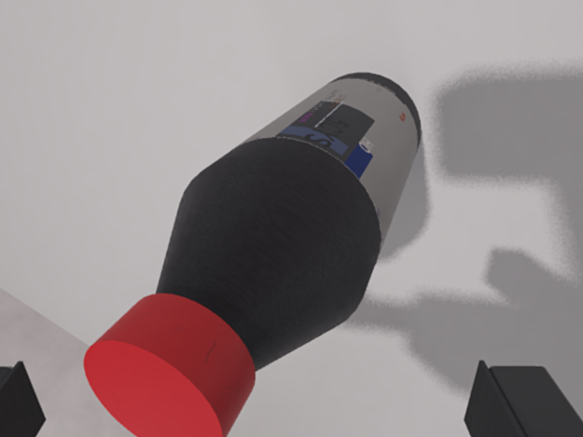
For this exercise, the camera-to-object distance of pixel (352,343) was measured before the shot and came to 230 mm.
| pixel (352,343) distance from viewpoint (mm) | 230 |
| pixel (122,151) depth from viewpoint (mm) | 226 |
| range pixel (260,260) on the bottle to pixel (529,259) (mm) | 142 |
